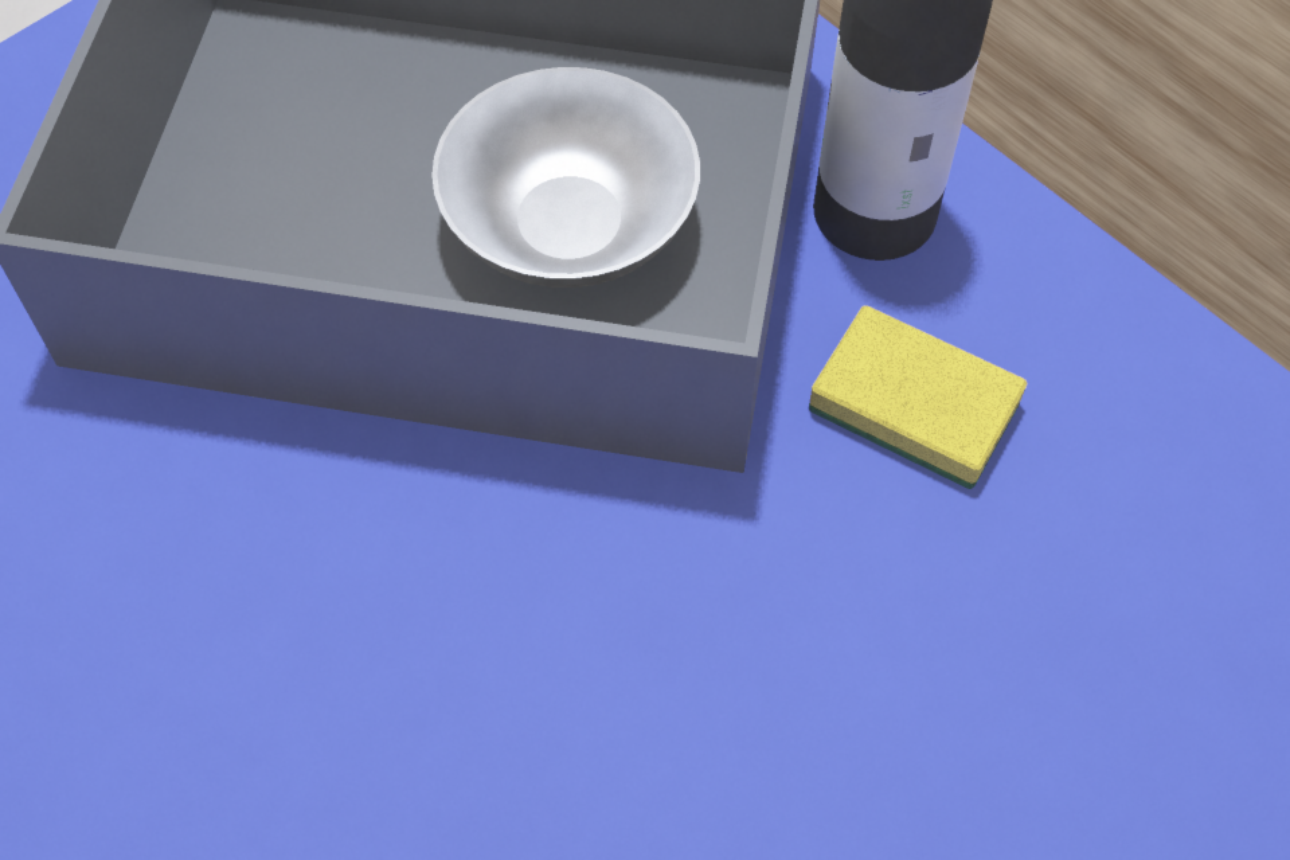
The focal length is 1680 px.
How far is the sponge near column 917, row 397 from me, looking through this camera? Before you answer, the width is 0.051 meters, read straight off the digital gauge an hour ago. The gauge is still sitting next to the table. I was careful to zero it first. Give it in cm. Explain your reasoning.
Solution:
Physical span = 5.1 cm (given)
Opposite edges: (889, 449), (941, 341)
Span in pixels = √((941 − 889)² + (449 − 341)²) = 120 px
Depth = focal length × physical span / span in pixels = 1680 × 5.1 / 120 = 71.4 cm
